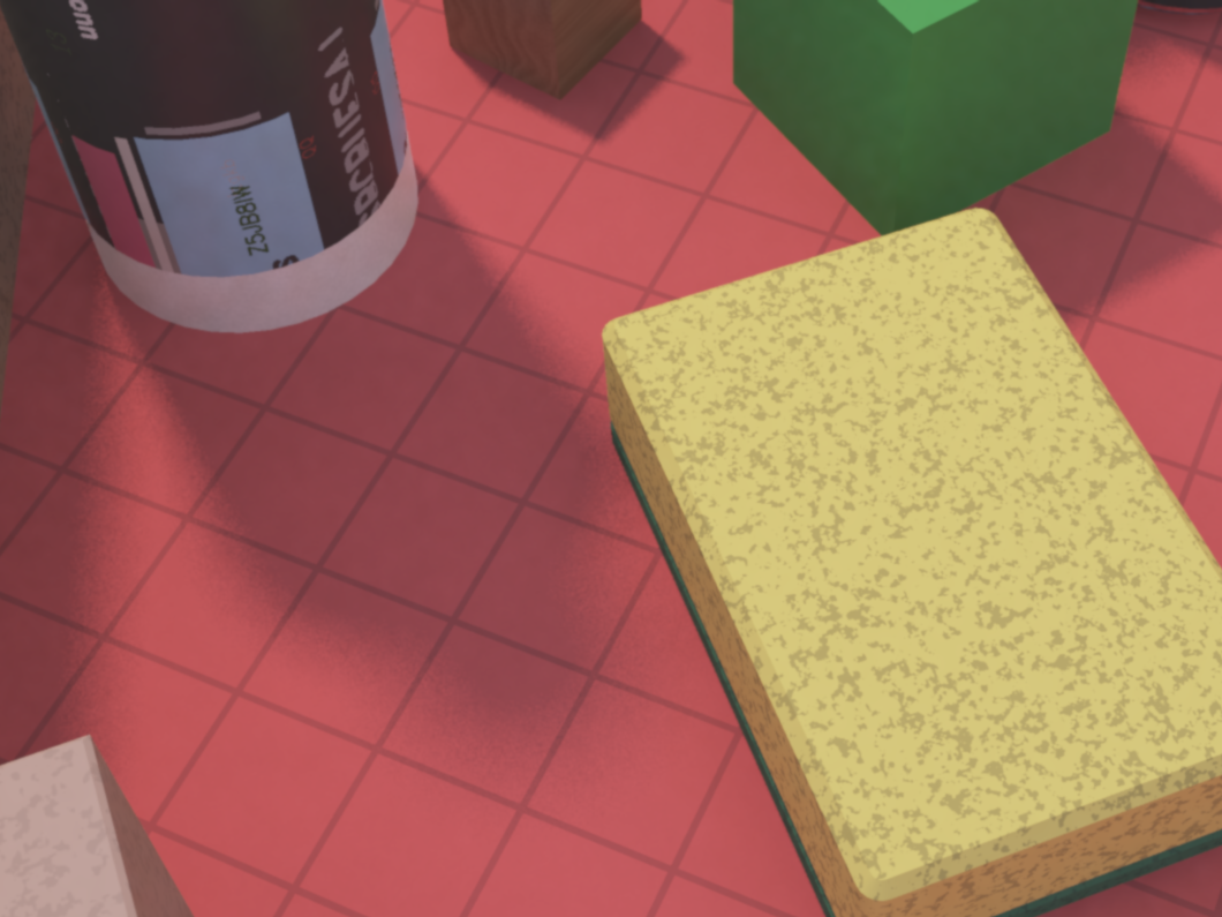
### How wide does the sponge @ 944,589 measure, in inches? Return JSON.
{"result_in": 2.8}

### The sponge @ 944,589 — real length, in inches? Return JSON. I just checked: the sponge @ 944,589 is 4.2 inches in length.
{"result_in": 4.2}

